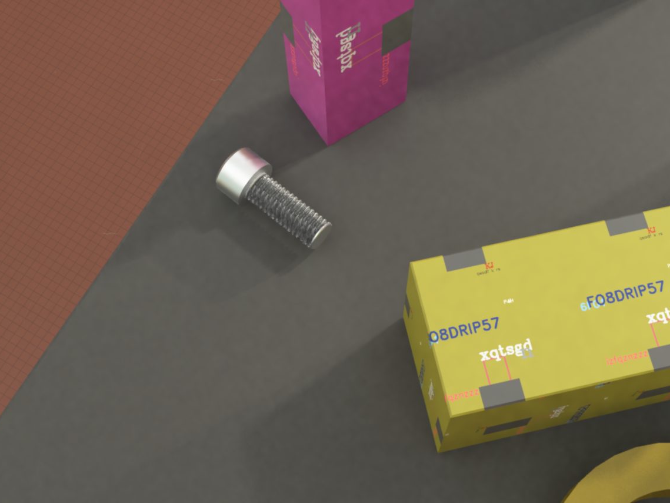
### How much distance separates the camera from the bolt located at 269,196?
535 millimeters

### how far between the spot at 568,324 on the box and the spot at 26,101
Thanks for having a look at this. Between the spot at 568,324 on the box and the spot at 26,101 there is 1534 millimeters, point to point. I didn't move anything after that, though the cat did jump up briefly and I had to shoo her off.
1534 millimeters

